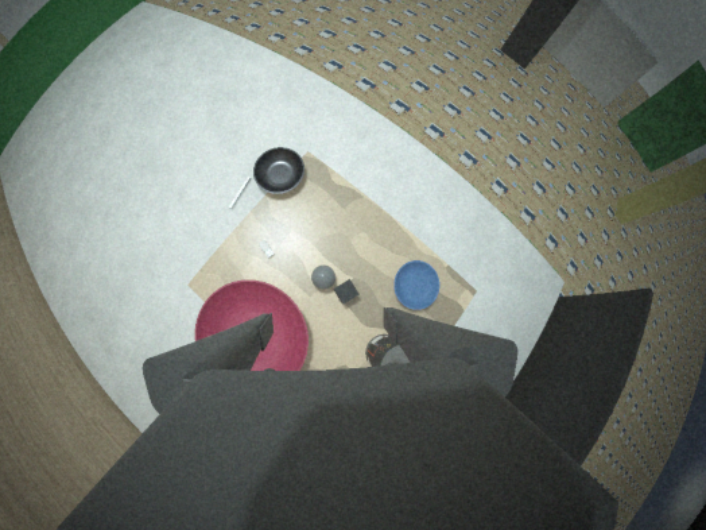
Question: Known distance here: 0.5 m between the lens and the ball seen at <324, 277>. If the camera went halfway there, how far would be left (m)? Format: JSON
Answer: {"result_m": 0.25}

